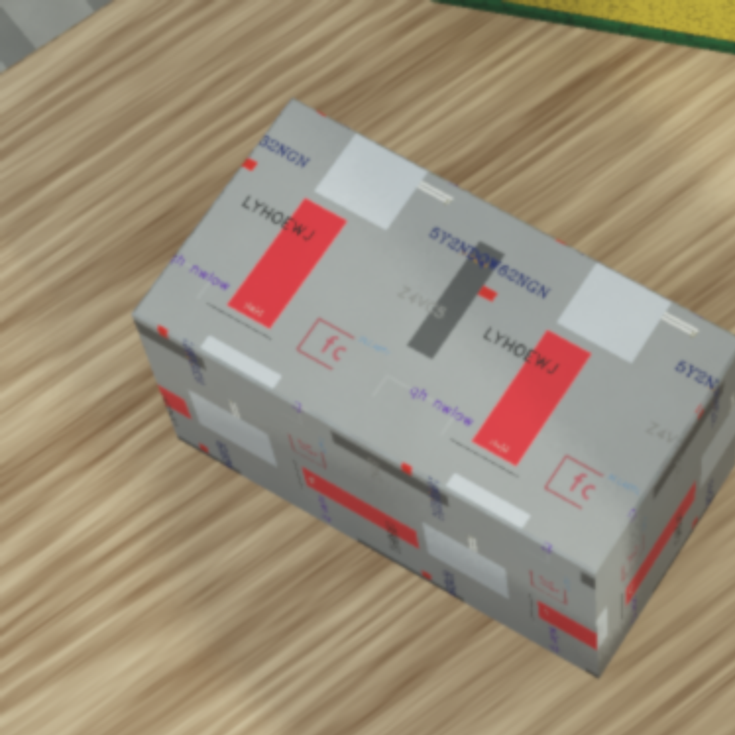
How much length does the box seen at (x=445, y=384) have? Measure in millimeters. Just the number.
141
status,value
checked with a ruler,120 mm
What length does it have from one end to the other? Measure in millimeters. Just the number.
120
